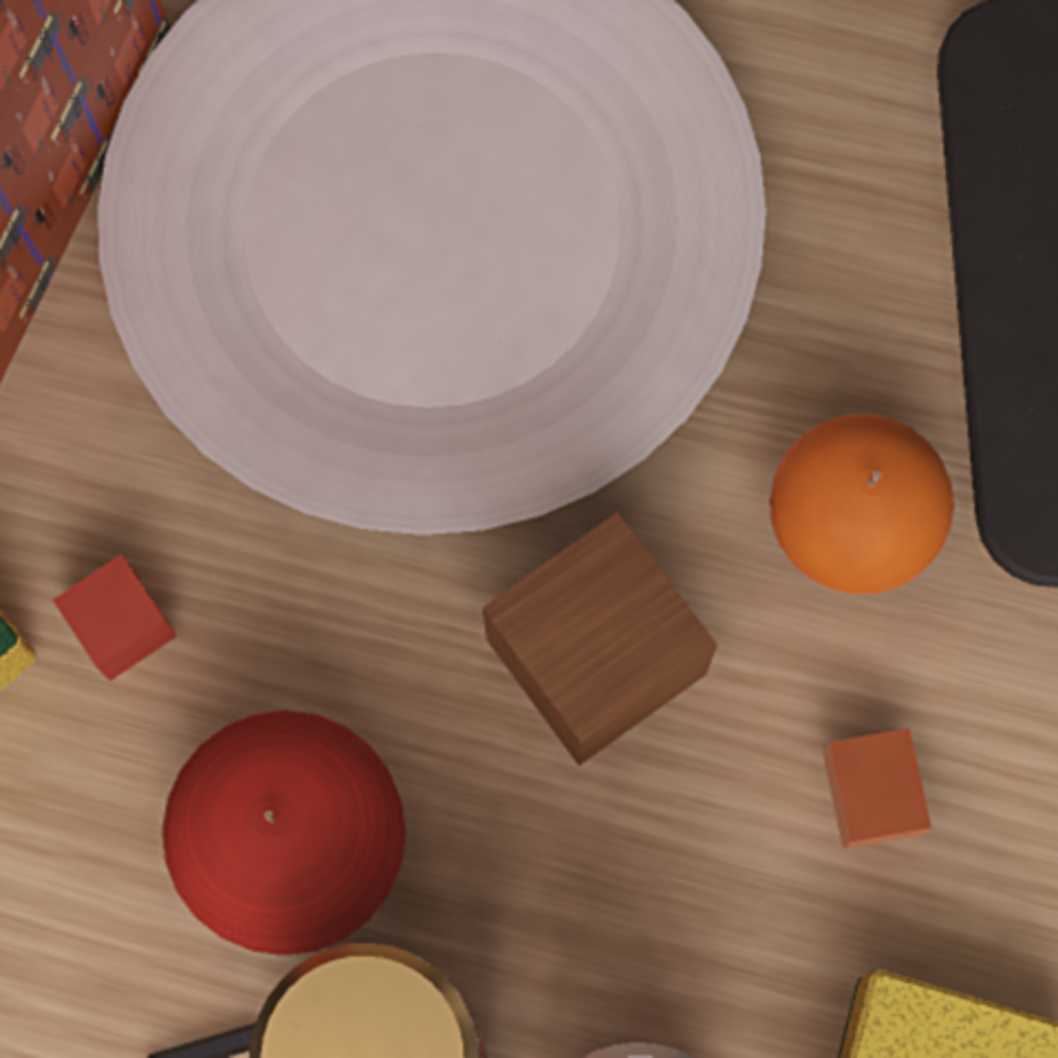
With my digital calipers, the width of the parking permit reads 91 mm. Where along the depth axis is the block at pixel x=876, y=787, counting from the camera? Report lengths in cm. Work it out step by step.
True size ~ 2.9 cm
Edges: (834, 797), (920, 779)
Size in the image = sqrt((920 - 834)**2 + (797 - 779)**2) = 88 px
Focal length ~ 2380 px
Distance = focal length * true size / size in the image = 2380 * 2.9 / 88 = 78.4 cm
